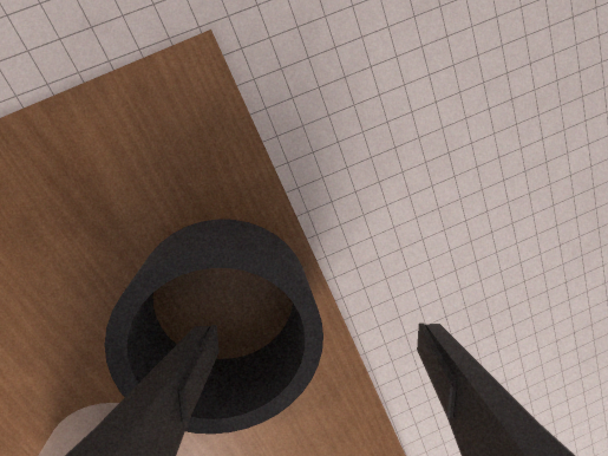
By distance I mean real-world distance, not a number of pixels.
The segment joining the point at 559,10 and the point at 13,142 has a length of 27.8 cm.
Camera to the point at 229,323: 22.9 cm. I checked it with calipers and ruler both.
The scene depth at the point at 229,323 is 22.9 cm.
